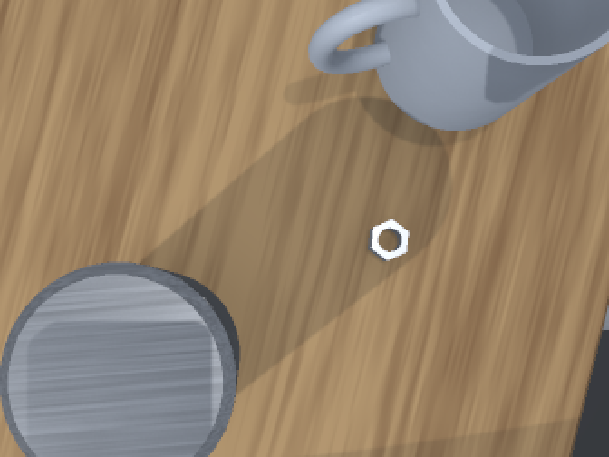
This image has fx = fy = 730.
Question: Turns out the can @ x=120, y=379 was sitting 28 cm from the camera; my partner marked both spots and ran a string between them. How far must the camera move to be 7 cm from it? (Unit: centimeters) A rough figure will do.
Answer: 21 cm

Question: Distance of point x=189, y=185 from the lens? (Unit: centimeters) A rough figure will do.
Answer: about 43 cm

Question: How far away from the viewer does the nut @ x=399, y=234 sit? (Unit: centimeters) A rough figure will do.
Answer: about 43 cm

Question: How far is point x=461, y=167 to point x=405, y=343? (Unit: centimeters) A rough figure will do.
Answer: about 11 cm

